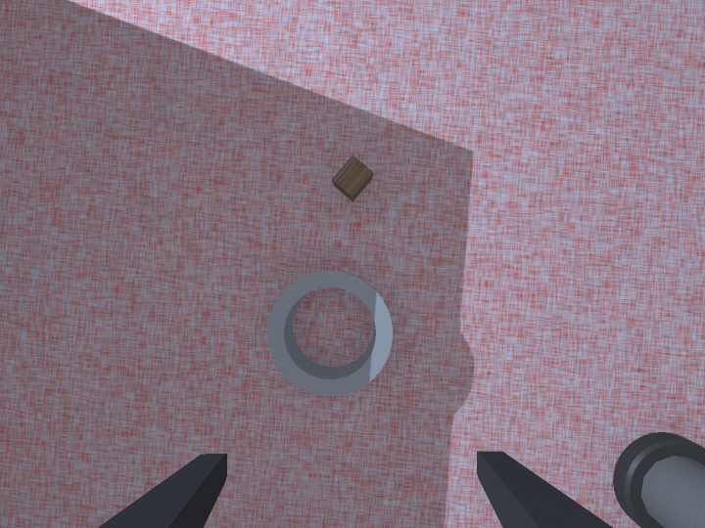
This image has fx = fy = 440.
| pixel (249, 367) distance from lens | 41.1 cm |
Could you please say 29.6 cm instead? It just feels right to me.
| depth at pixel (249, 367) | 41.1 cm |
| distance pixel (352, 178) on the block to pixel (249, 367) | 19.9 cm |
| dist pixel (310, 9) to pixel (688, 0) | 35.2 cm |
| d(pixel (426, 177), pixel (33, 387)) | 41.9 cm |
